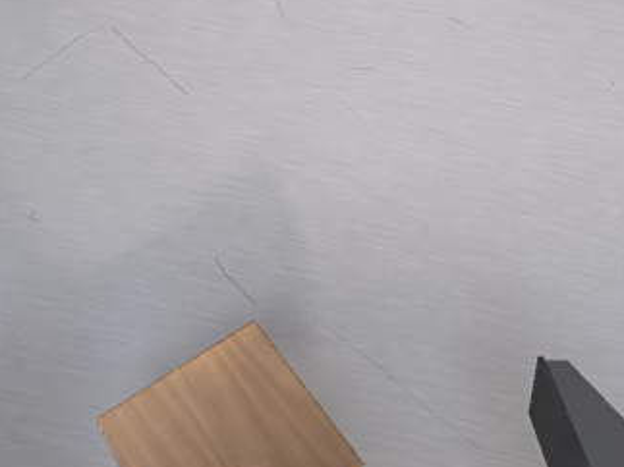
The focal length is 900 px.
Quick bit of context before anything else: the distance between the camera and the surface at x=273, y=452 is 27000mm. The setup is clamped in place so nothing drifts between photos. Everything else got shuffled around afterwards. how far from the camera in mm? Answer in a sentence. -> Roughly 180mm. The 27000mm figure must have the wrong number or unit.
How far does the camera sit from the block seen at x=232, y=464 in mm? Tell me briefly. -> About 178mm from the camera.
